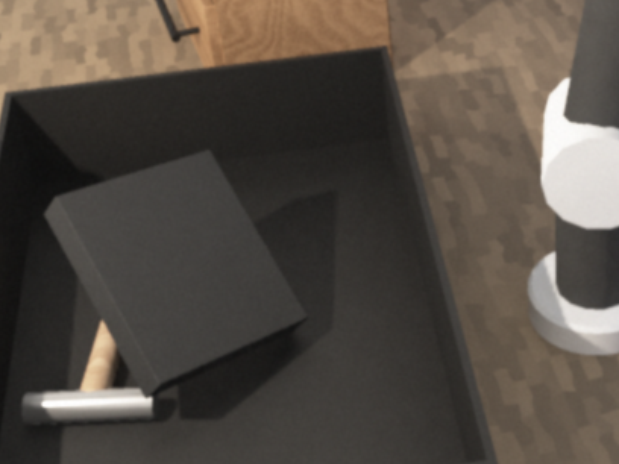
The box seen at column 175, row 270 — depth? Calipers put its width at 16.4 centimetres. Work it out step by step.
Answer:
Physical span = 16.4 cm (your figure)
Edges: (96, 307), (251, 222)
Span in pixels = √((251 − 96)² + (307 − 222)²) = 177 px
Focal length ≈ 1290 px
Depth = focal length × physical span ÷ span in pixels = 1290 × 16.4 ÷ 177 = 119.5 cm
